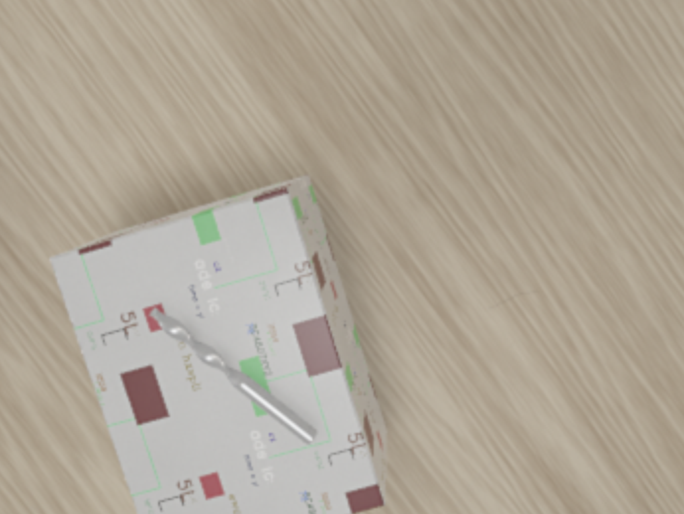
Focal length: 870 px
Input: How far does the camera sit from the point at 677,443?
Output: 15 in
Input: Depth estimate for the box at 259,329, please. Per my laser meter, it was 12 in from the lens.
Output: 12 in
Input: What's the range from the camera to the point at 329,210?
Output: 15 in
